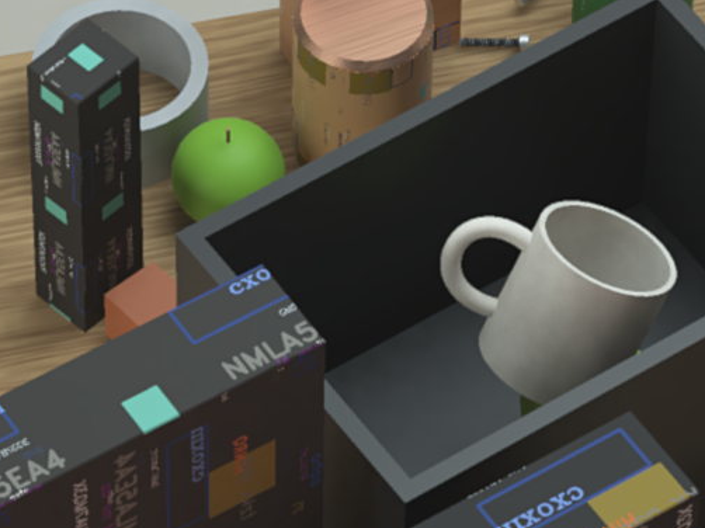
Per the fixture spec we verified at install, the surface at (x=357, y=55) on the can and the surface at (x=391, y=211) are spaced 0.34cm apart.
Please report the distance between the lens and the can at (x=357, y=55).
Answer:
349cm.
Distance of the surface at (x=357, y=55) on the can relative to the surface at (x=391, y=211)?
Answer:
About 11cm, going by the photo. Is 0.34cm a typo?
